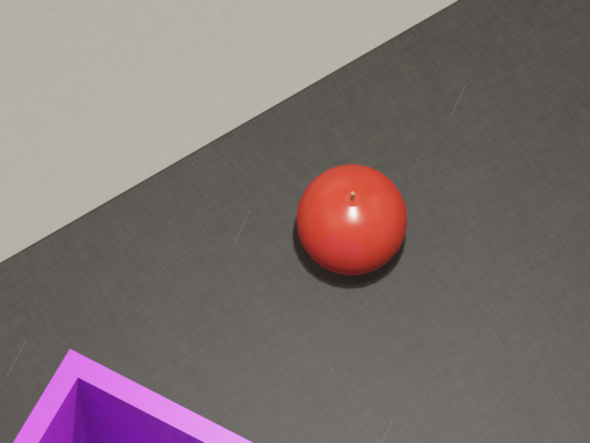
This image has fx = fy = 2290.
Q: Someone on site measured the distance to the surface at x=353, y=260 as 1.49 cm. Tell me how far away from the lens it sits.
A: Roughly 1.49 m. The 1.49 cm figure must have the wrong number or unit.
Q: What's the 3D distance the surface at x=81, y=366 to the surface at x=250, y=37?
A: Approx. 1.06 m
